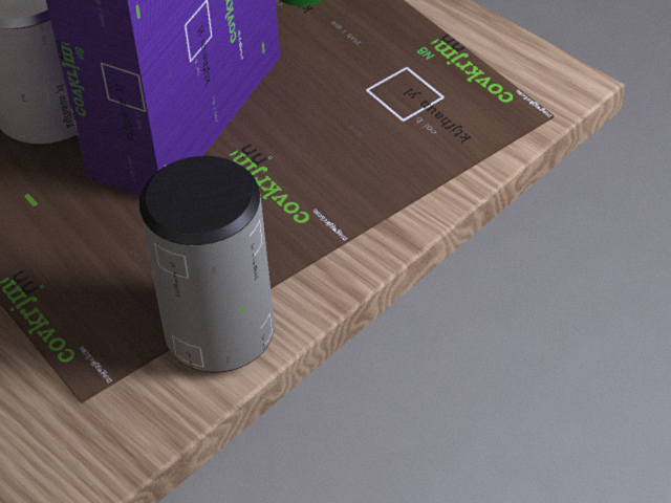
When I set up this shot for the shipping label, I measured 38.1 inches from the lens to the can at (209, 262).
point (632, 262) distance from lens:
85.4 inches
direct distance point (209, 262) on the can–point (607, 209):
53.8 inches
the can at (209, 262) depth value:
38.1 inches
